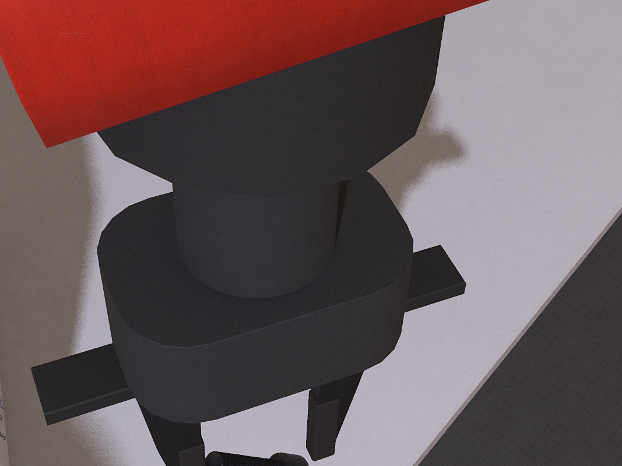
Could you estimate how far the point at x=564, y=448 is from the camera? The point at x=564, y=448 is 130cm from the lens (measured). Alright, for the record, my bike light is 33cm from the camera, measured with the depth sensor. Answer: 130cm
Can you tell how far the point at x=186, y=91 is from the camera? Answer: 17.5cm
